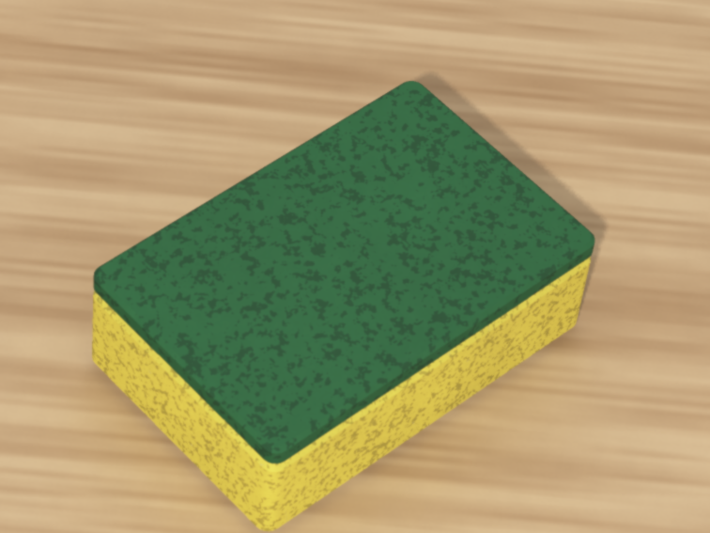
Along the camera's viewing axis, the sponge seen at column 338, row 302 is 25.6 inches out.
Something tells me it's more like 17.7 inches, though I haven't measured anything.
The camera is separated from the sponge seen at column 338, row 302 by 25.6 inches.
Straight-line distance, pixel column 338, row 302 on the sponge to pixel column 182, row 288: 1.4 inches.
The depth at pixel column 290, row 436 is 24.6 inches.
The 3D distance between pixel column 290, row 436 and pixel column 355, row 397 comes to 0.7 inches.
